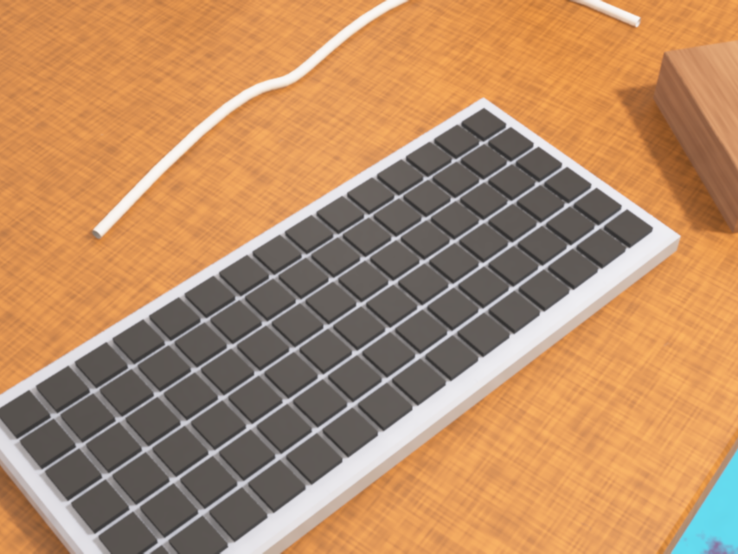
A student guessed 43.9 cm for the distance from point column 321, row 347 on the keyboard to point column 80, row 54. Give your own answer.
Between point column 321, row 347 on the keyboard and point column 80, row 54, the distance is 25.7 cm.
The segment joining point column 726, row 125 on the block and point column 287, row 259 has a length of 22.2 cm.
